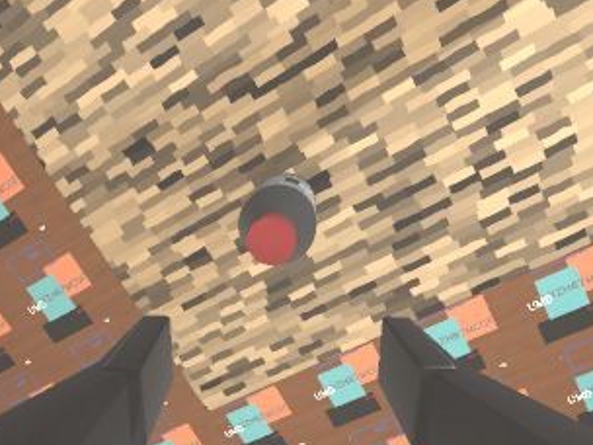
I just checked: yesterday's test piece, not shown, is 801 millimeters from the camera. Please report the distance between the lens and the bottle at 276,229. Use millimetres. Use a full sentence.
The distance from the camera to the bottle at 276,229 is 267 millimeters.
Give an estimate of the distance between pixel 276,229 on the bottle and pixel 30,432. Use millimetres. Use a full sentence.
From pixel 276,229 on the bottle to pixel 30,432 it is 201 millimeters.
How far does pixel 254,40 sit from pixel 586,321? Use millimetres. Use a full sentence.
The direct distance between pixel 586,321 and pixel 254,40 works out to 1341 millimeters.
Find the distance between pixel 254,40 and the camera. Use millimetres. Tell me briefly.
The z-distance from the camera to pixel 254,40 is 384 millimeters.
